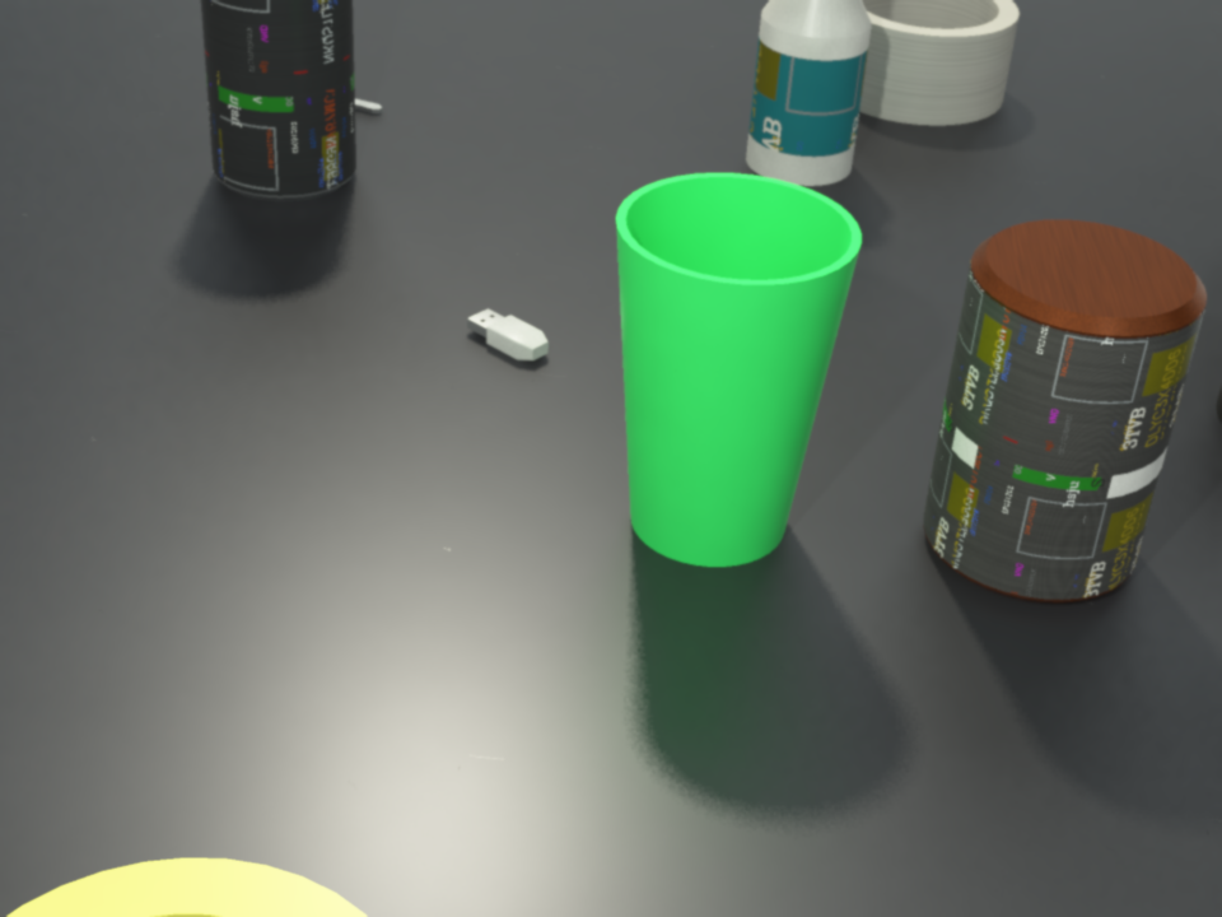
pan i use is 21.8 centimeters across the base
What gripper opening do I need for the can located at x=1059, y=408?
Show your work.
Distance ≈ 59.0 cm
Endpoints: (949, 383), (1169, 438)
Size in the image = √((1169 − 949)² + (438 − 383)²) = 227 px
Focal length ≈ 1820 px
True size = distance × size in the image ÷ focal length = 59.0 × 227 ÷ 1820 = 7.4 cm
